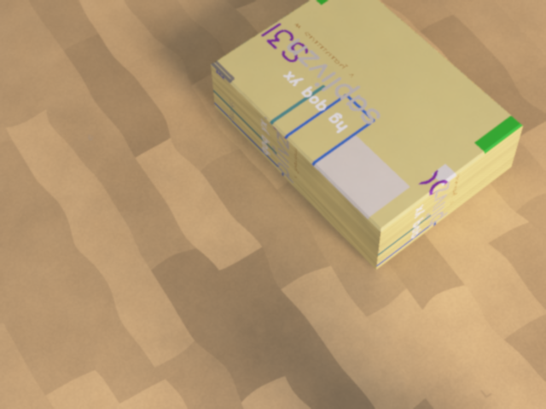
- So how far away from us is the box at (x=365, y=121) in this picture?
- ~16.2 inches.
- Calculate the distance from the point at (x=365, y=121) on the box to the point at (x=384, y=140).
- ~0.4 inches.
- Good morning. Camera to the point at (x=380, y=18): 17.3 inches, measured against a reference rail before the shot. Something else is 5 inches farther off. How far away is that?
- 22.3 inches.
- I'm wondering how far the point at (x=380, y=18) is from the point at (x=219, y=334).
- ~5.2 inches.
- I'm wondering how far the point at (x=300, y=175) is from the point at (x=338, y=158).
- ~0.8 inches.
